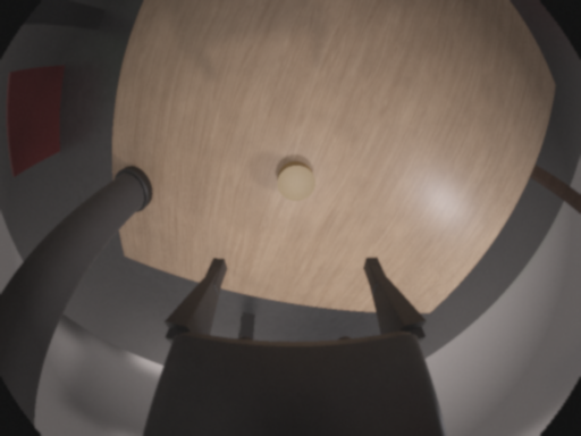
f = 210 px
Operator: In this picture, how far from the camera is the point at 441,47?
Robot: 0.193 m.
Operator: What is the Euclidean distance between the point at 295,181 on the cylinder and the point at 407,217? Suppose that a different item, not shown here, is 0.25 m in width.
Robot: 0.249 m.
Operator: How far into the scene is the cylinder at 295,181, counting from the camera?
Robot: 0.3 m.
